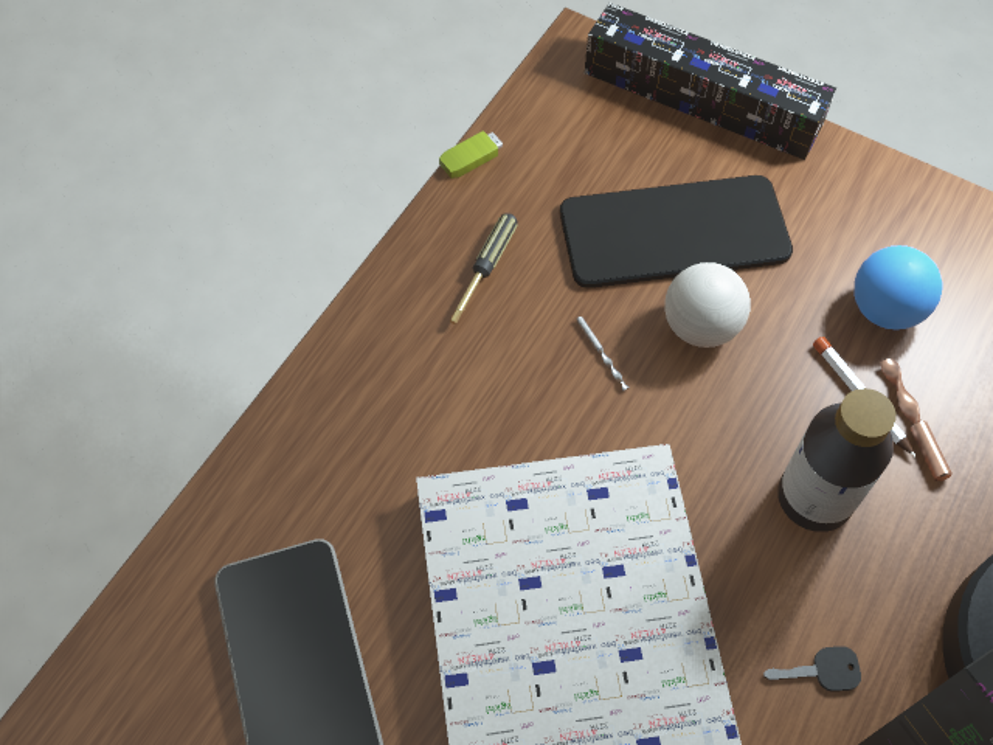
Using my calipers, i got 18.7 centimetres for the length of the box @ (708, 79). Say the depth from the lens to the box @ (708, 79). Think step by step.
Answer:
True size = 18.7 cm, as given
Edges: (588, 33), (822, 124)
Size in pixels = √((822 - 588)² + (124 - 33)²) = 251 px
Focal length ≈ 1160 px
Distance from the camera = focal length · true size / size in pixels = 1160 · 18.7 / 251 = 86.4 cm
